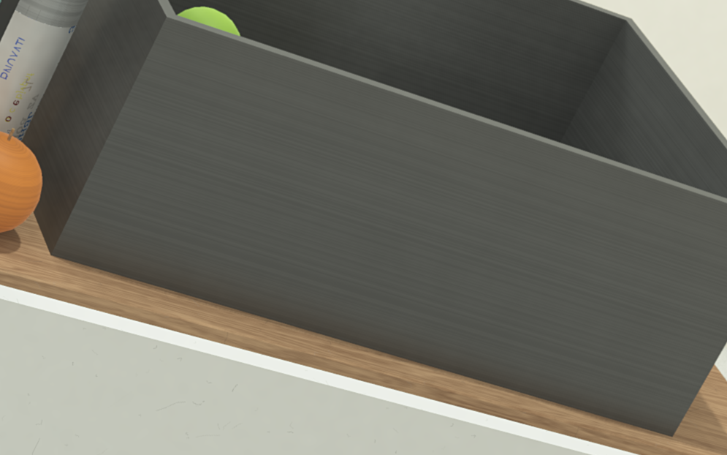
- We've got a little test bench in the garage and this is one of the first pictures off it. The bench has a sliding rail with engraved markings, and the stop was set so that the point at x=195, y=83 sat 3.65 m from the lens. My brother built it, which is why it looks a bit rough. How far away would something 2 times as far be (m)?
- 7.3 m.
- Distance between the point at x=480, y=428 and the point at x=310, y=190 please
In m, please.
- 0.47 m.
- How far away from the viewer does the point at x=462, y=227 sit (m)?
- 3.84 m.
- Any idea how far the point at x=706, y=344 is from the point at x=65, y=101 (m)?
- 0.83 m.
